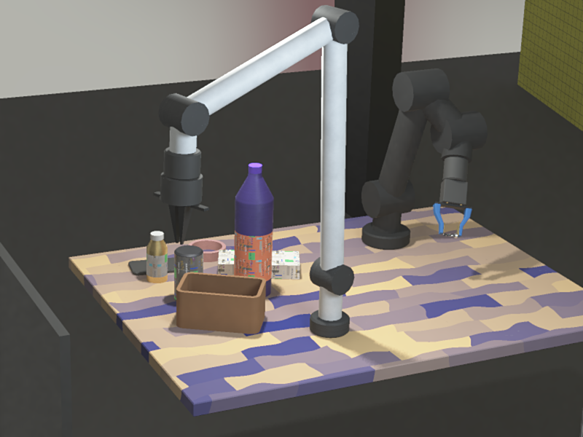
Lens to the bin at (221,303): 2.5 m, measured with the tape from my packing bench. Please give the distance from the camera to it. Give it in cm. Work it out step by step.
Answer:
Depth ≈ 250.0 cm (given)
No estimate is needed, so the answer is 250.0 cm.
